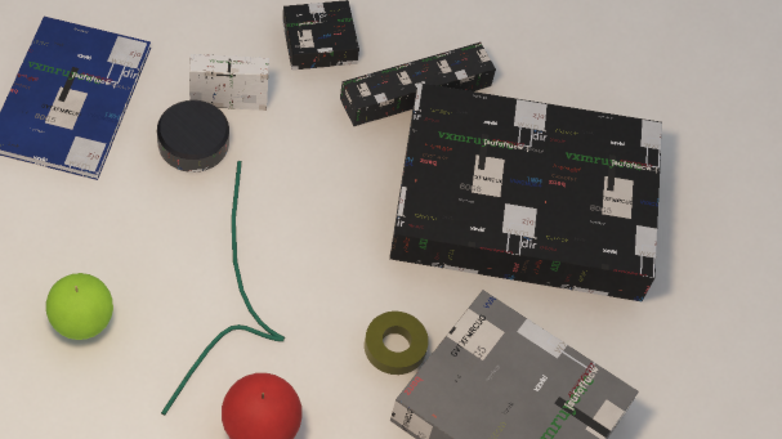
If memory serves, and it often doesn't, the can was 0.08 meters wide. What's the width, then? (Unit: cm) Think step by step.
Distance ~ 166.2 cm
Opposite edges: (157, 136), (228, 136)
Size in the image = 228 - 157 = 71 px
Focal length ~ 1430 px
Physical size = distance * size in the image / focal length = 166.2 * 71 / 1430 = 8.3 cm
